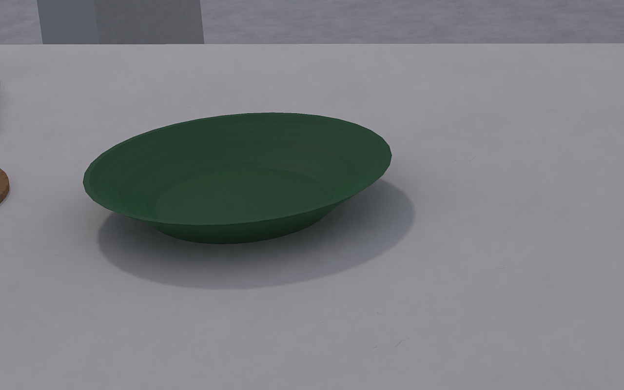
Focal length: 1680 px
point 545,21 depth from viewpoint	4171 mm.
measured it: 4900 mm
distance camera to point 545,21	4900 mm.
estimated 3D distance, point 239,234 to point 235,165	122 mm.
